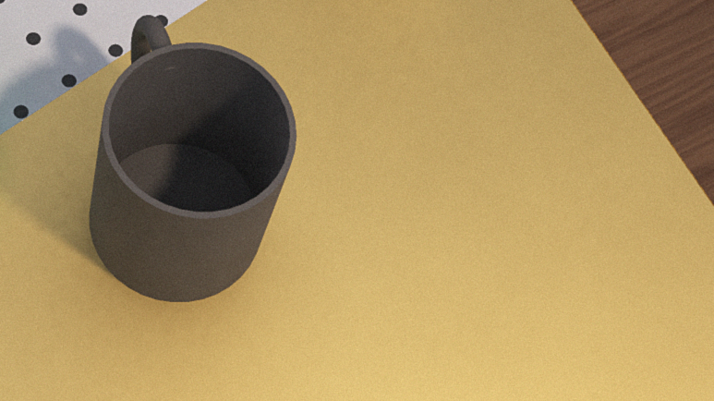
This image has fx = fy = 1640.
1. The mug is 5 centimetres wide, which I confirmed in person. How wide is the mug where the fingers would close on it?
5 centimetres
